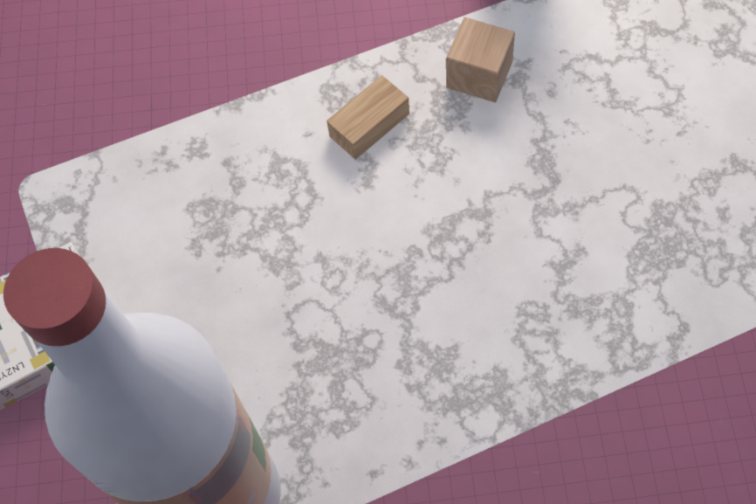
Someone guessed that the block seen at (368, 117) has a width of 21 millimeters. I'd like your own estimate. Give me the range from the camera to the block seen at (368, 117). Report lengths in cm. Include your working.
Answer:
Actual span: about 3.2 cm
Edge pixels: (353, 98), (383, 134)
Span in the image = sqrt((383 - 353)^2 + (134 - 98)^2) = 47 px
Focal length: about 1110 px
Distance = focal length * actual span / span in the image = 1110 * 3.2 / 47 = 75.6 cm
